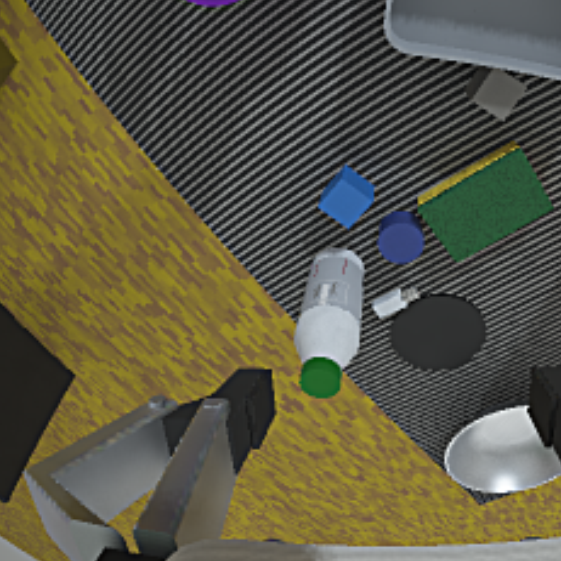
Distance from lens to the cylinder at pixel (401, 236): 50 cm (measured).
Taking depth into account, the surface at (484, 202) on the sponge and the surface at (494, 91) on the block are 12 cm apart.
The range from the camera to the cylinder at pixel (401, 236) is 50 cm.
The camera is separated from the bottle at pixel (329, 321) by 45 cm.
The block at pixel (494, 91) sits 38 cm from the camera.
